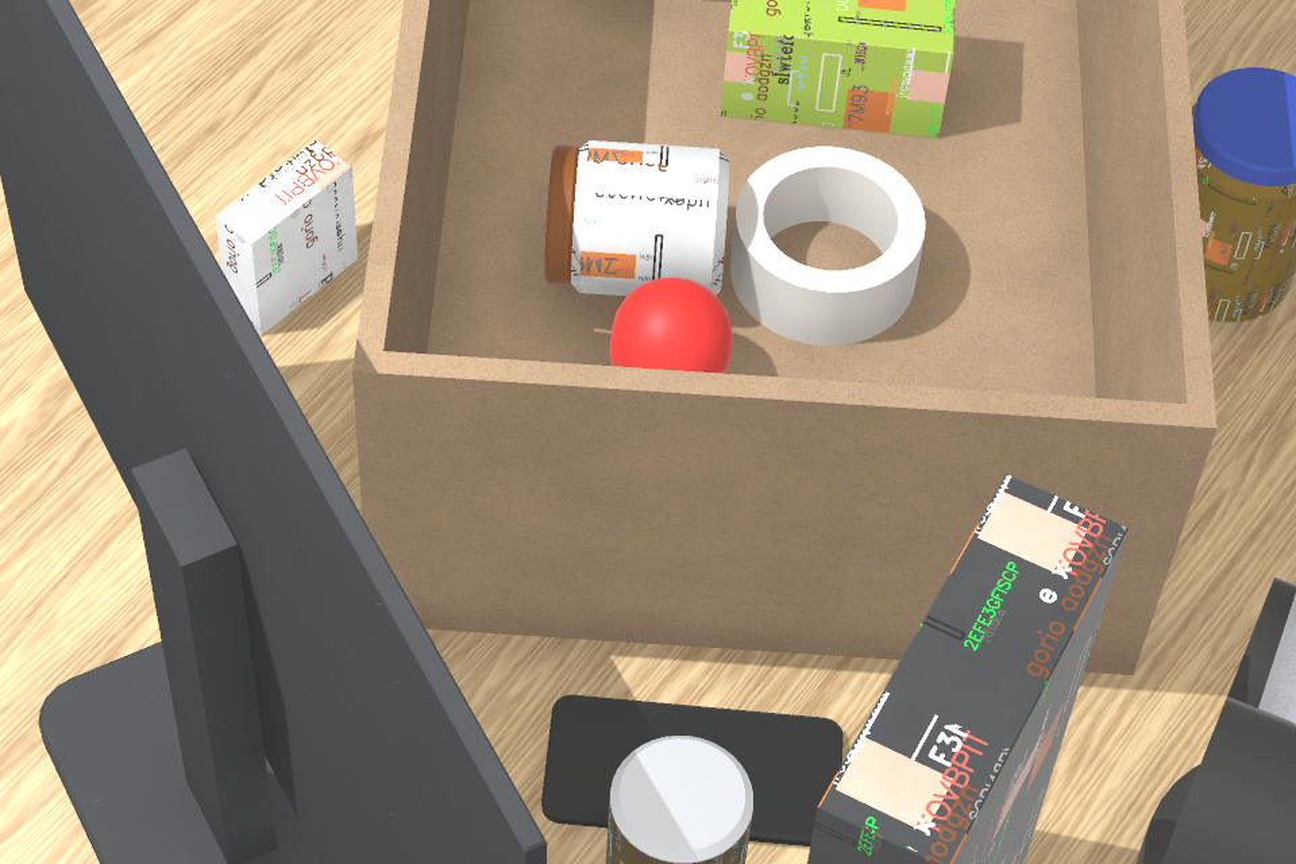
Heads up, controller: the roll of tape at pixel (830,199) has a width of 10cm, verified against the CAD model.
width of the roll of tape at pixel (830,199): 10cm
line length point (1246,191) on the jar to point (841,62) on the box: 25cm
